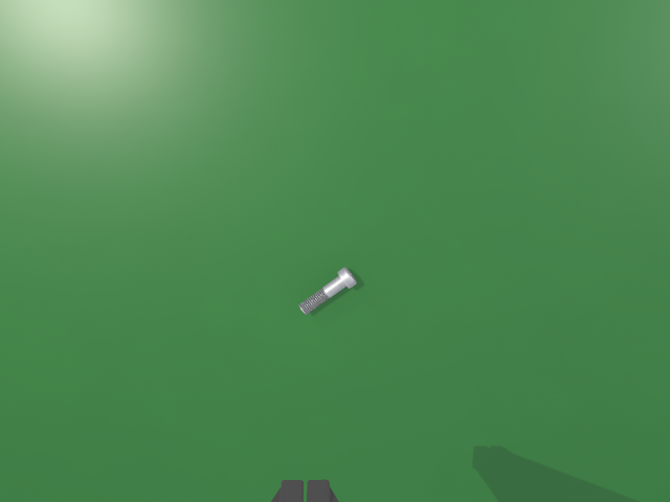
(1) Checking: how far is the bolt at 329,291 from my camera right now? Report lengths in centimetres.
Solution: I'd estimate 25.7 cm.
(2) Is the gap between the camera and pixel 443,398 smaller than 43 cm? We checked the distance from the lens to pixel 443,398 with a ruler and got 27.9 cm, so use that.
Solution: Yes
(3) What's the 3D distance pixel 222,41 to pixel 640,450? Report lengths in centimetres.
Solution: I get 27.7 cm.
